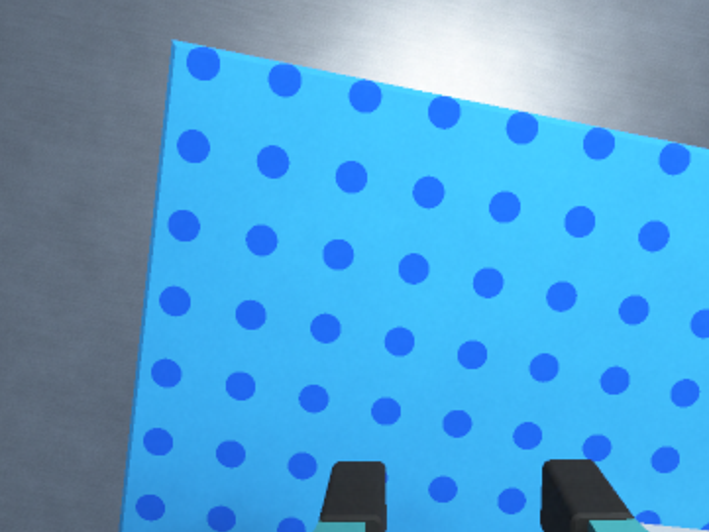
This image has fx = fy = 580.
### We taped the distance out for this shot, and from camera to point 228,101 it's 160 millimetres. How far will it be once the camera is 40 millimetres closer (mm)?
120 millimetres

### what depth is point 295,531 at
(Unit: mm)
173 millimetres

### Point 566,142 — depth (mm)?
155 millimetres

